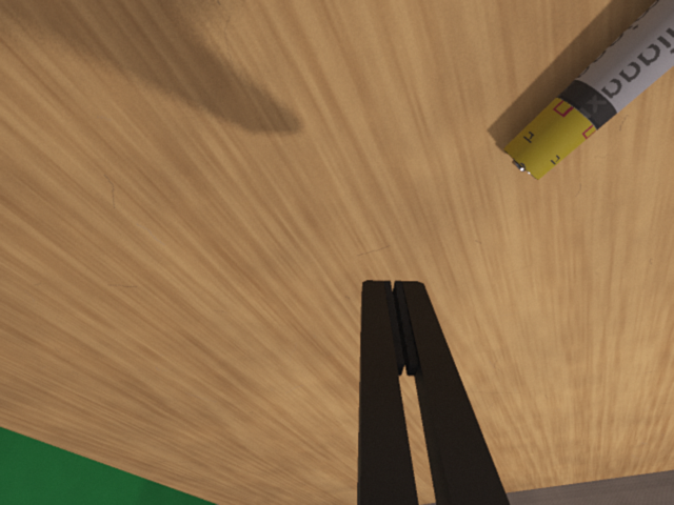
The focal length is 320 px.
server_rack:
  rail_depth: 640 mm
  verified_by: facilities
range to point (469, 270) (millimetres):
177
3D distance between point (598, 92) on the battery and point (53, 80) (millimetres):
186
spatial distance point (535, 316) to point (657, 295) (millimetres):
68
